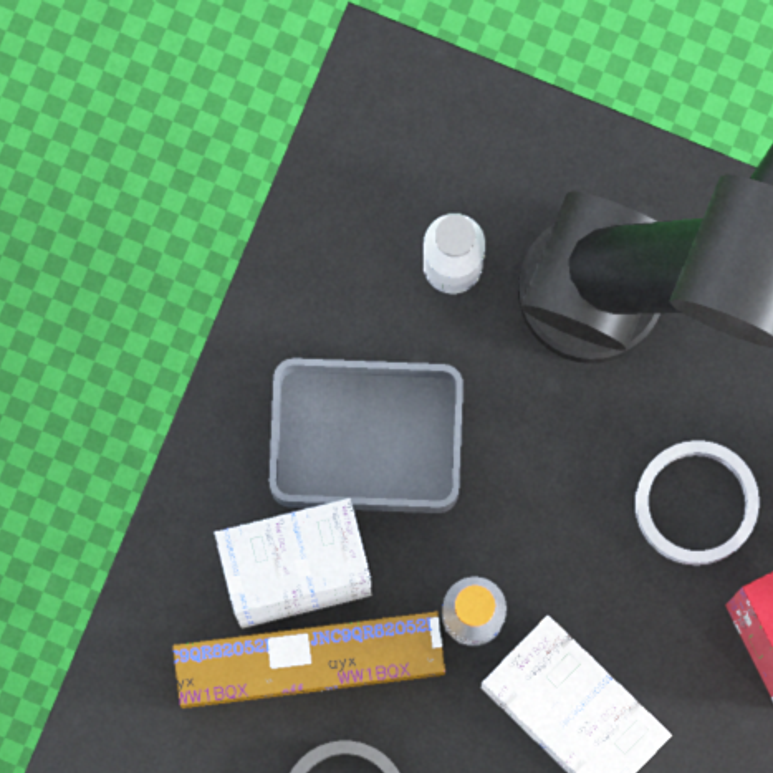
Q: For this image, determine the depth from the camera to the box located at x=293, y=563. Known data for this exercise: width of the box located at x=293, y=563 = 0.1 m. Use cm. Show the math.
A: Physical size = 10.0 cm (given)
Opposite edges: (226, 580), (361, 546)
Apparent size = √((361 - 226)² + (580 - 546)²) = 139 px
Focal length ≈ 4620 px
Distance = focal length · physical size / apparent size = 4620 · 10.0 / 139 = 332.4 cm
